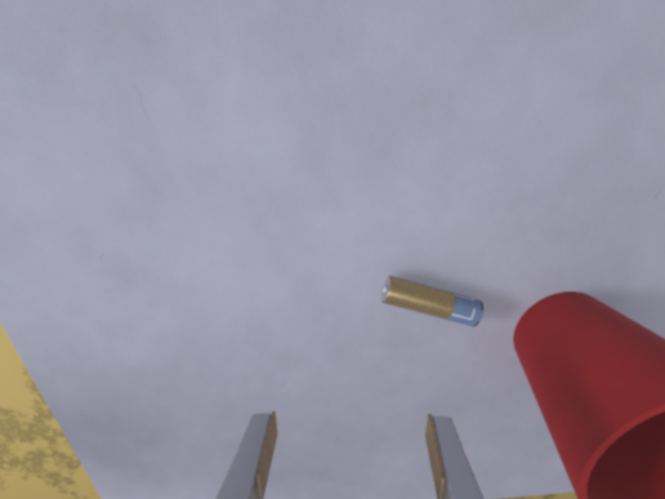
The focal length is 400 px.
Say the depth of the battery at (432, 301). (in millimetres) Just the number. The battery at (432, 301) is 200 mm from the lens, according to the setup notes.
200
